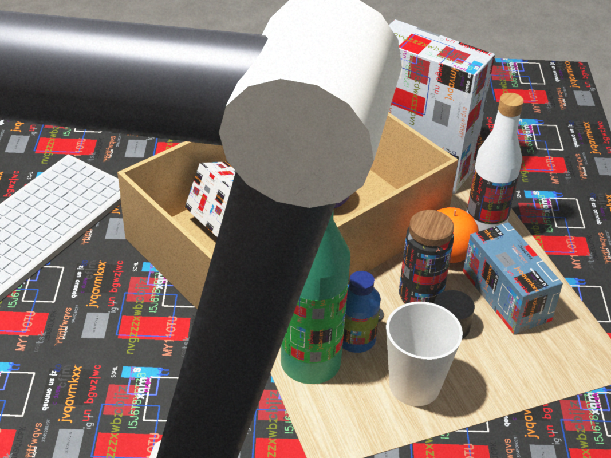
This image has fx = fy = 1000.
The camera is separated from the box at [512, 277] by 127.7 cm.
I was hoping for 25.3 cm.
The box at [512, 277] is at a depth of 127.7 cm.
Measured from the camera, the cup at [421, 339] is 122.8 cm away.
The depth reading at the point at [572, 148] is 160.1 cm.
